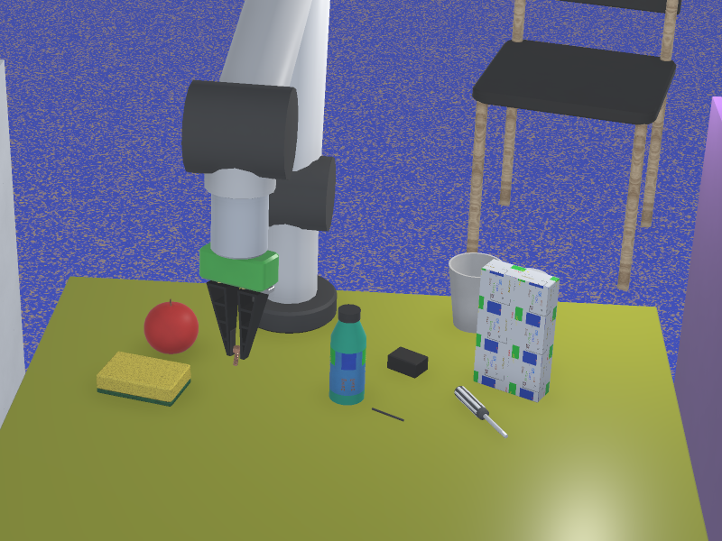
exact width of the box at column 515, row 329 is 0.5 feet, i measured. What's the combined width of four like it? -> 2 feet
